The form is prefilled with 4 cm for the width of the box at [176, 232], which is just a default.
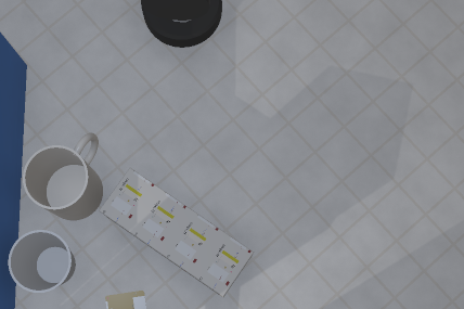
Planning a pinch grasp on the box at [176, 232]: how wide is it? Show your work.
Distance ≈ 82.2 cm
Endpoints: (160, 254), (191, 210)
Apparent size = √((191 - 160)² + (254 - 210)²) = 54 px
Focal length ≈ 640 px
Physical size = distance · apparent size / focal length = 82.2 · 54 / 640 = 6.9 cm
